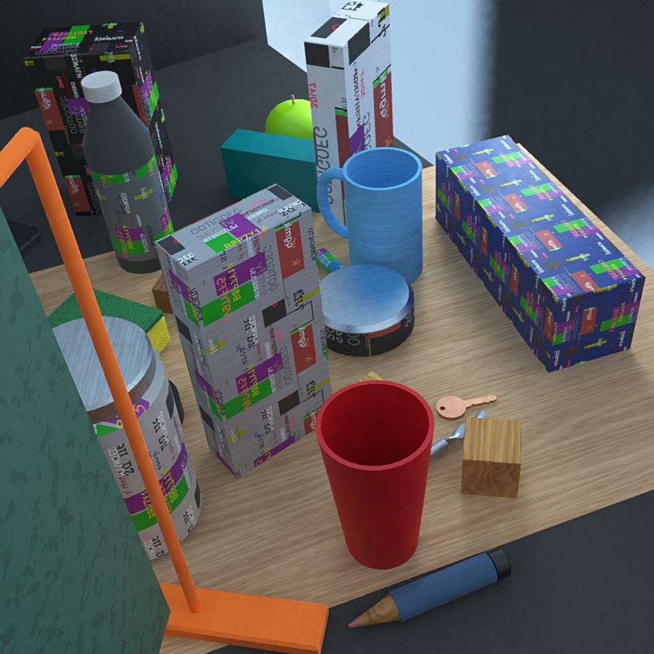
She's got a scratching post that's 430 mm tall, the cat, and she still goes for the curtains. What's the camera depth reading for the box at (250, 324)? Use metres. 0.542
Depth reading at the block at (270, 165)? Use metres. 0.836
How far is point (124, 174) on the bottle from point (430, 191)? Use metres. 0.305
